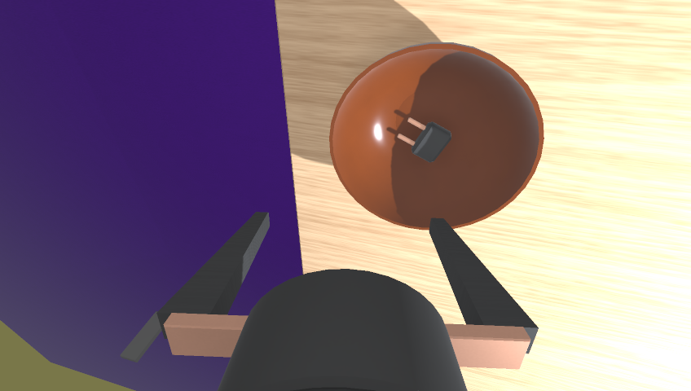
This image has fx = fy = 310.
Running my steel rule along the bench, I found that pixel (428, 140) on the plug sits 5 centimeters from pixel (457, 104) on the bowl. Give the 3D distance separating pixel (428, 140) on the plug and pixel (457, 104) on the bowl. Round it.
5 centimeters.
